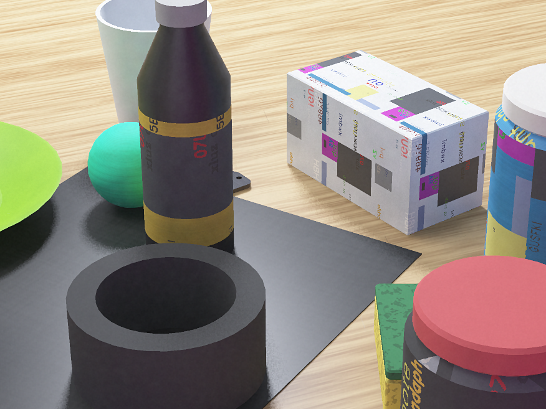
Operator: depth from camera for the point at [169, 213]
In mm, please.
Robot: 857
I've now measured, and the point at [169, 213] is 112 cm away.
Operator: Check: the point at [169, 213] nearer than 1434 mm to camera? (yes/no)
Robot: yes
